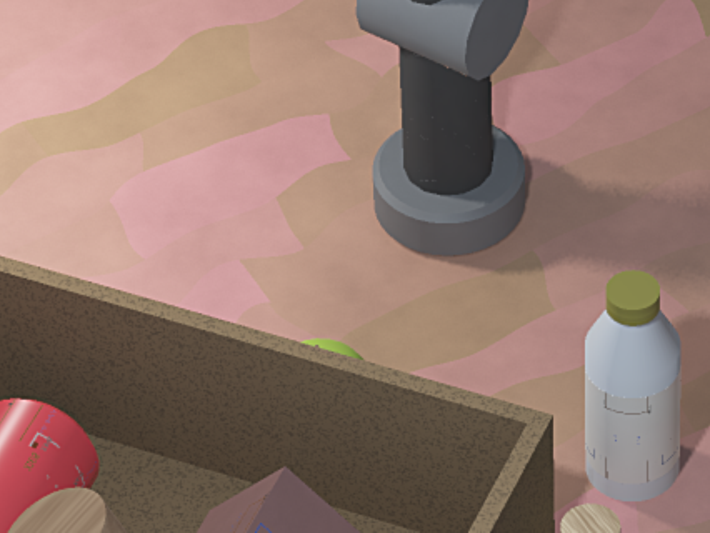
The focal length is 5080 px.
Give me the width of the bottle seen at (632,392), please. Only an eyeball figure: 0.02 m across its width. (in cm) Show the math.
Depth ≈ 280.7 cm
Edges: (585, 385), (679, 385)
Size in the image = 679 - 585 = 94 px
True size = depth × size in the image / focal length = 280.7 × 94 / 5080 = 5.2 cm
